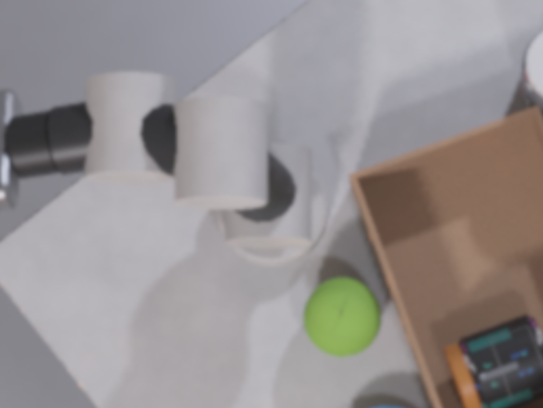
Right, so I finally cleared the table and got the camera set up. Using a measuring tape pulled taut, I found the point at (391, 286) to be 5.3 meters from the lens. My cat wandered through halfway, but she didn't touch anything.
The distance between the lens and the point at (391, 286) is 5.3 meters.
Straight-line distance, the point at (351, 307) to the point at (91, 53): 1.4 meters.
